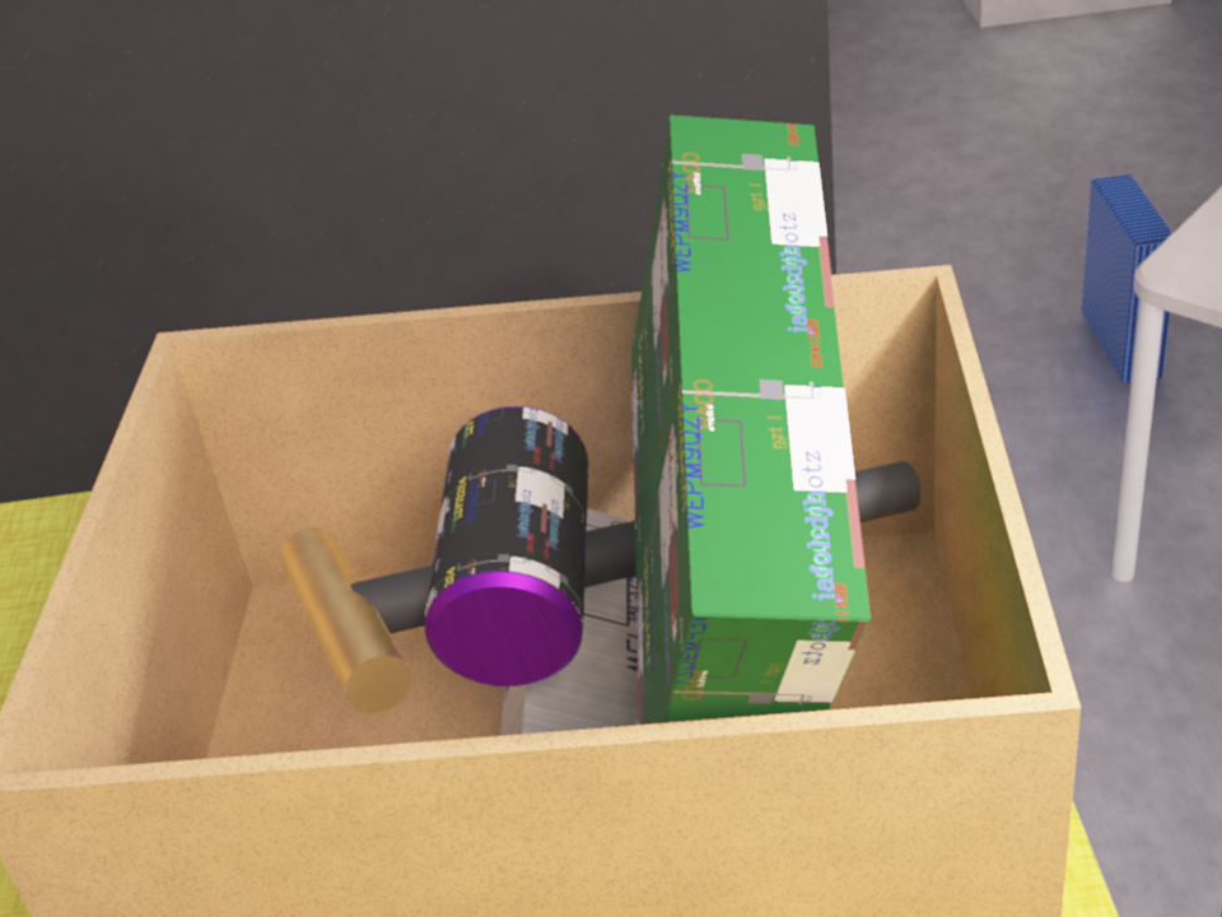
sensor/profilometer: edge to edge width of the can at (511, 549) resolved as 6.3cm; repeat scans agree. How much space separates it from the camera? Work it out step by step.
Actual size = 6.3 cm (from the question)
Endpoints: (435, 540), (584, 552)
Size in the image = √((584 - 435)² + (552 - 540)²) = 149 px
Focal length ≈ 1630 px
Depth = focal length × actual size / size in the image = 1630 × 6.3 / 149 = 68.9 cm
